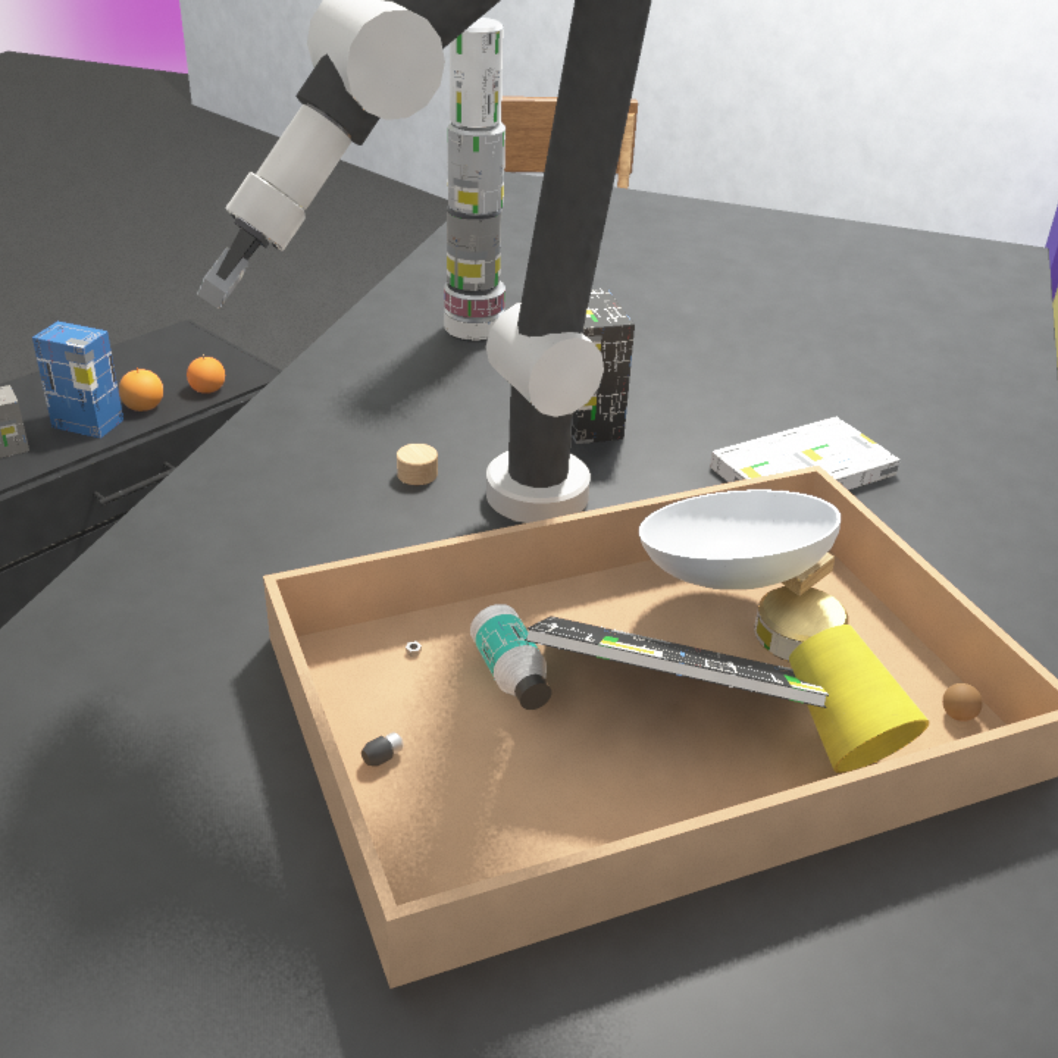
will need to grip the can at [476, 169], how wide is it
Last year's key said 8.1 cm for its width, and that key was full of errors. 7 cm
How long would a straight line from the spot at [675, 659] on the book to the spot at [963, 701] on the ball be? 27.8 cm
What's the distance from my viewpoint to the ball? 104.8 cm
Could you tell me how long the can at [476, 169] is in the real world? 10.5 cm
